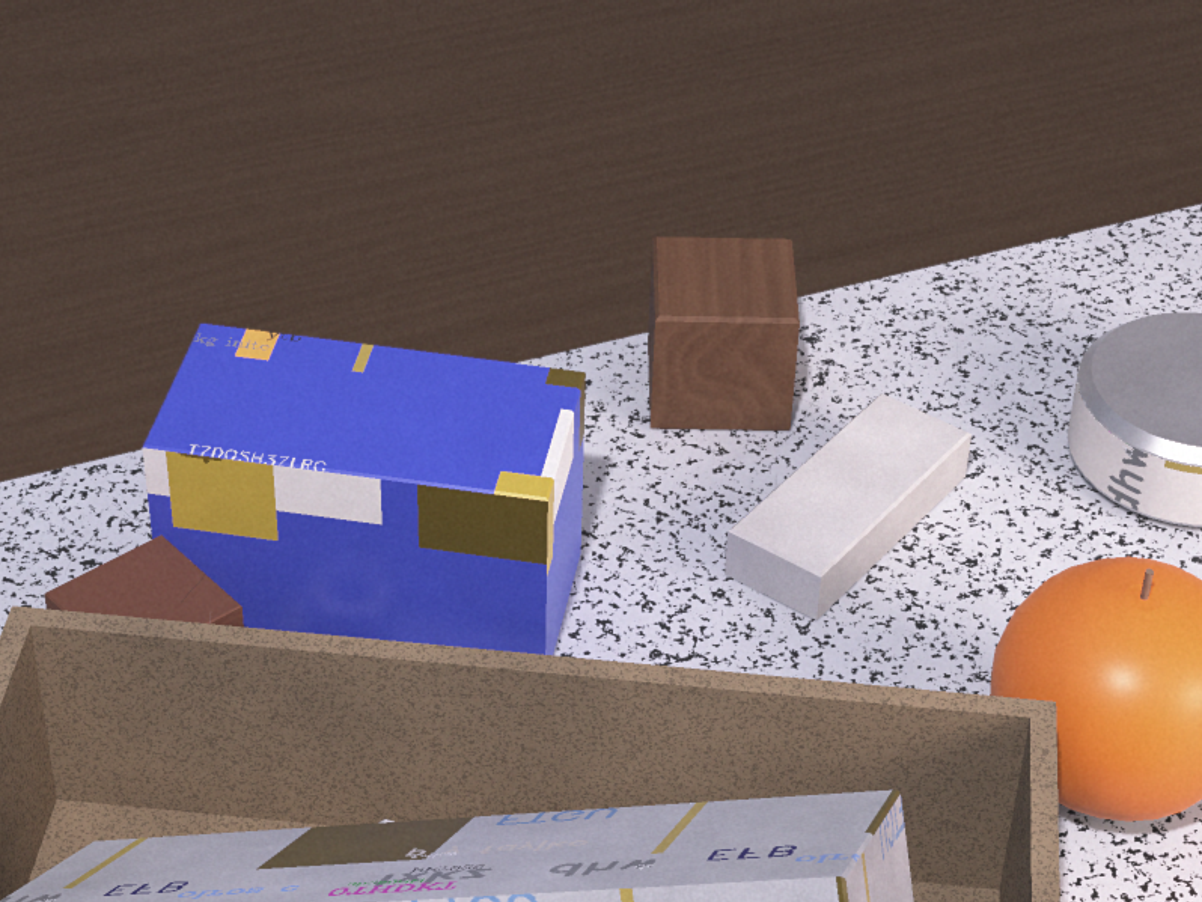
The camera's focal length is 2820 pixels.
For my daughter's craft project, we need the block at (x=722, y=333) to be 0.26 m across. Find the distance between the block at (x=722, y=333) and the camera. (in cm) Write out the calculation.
Actual span: about 5.1 cm
Edge pixels: (648, 332), (797, 335)
Apparent span = sqrt((797 - 648)^2 + (335 - 332)^2) = 149 px
Distance = focal length * actual span / apparent span = 2820 * 5.1 / 149 = 96.5 cm
